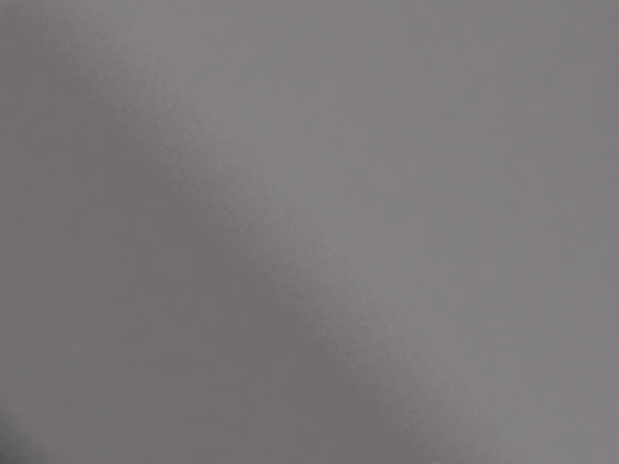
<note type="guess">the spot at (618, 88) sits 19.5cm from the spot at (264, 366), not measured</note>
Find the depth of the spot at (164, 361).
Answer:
It's 58.8cm away.
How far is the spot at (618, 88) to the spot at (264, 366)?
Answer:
Straight line: 4.8cm.
